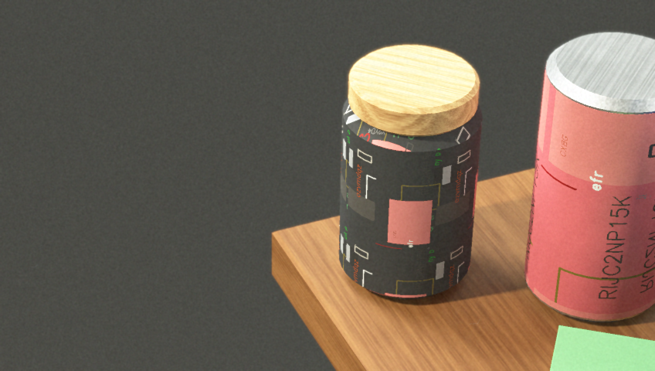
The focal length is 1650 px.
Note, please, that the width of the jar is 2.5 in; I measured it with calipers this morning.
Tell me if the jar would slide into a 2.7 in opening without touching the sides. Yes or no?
Yes.
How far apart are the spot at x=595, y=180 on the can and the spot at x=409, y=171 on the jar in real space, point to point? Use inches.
3.3
